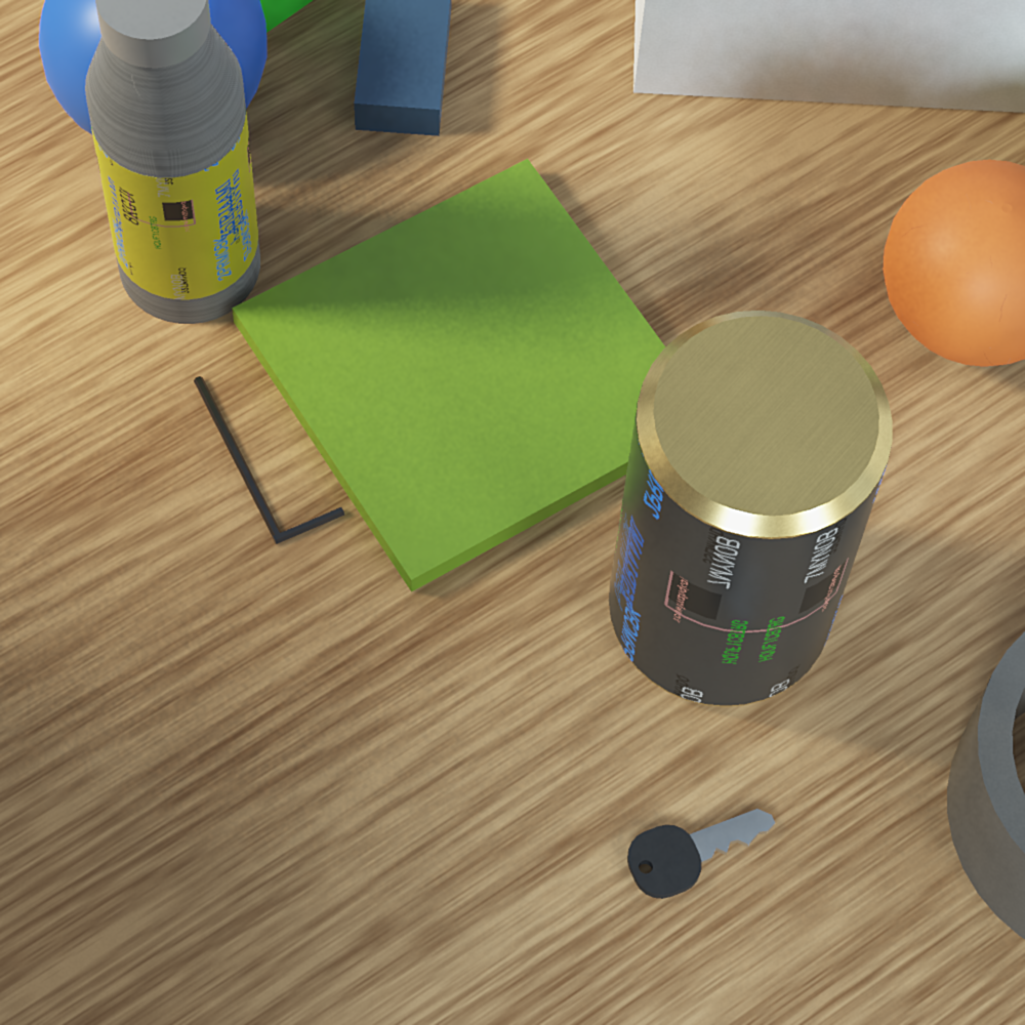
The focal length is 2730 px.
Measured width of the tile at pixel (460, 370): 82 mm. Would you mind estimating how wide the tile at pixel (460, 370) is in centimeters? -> 8.2
